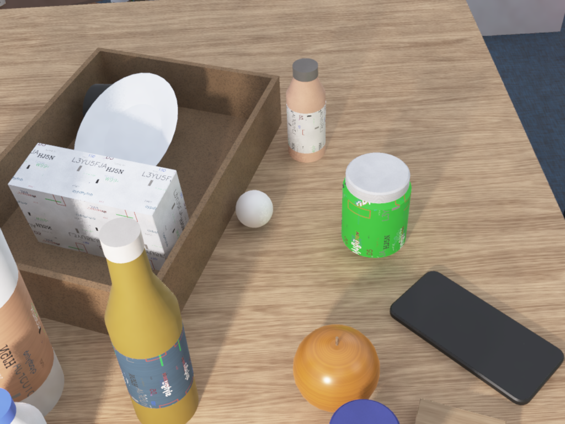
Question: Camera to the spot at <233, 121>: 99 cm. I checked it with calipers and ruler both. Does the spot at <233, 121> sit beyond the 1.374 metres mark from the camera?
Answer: Nope

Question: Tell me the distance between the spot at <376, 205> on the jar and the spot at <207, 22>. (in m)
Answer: Approximately 0.564 metres

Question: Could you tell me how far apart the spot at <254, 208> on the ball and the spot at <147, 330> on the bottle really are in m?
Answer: Approximately 0.276 metres

